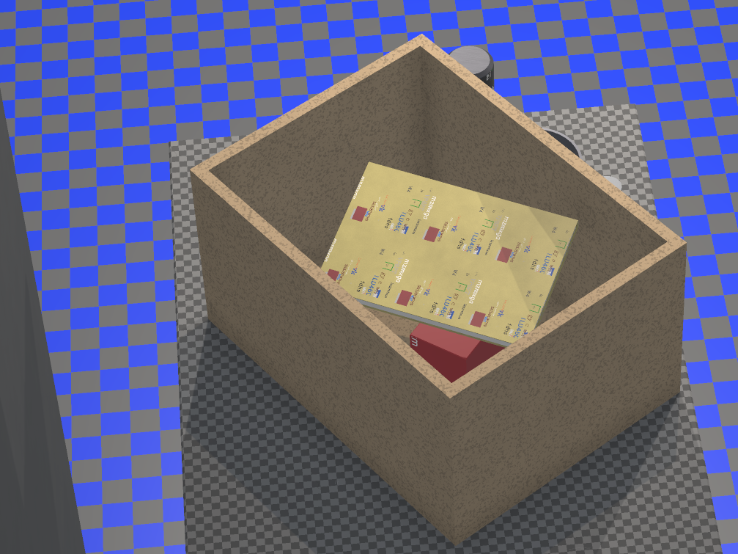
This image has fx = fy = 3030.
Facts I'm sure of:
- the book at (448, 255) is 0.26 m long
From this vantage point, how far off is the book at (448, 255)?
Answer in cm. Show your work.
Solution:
Physical size ≈ 26.0 cm (from the question)
Opposite edges: (340, 225), (553, 287)
Size in pixels = √((553 - 340)² + (287 - 225)²) = 222 px
Distance from the camera = focal length × physical size / size in pixels = 3030 × 26.0 / 222 = 354.9 cm
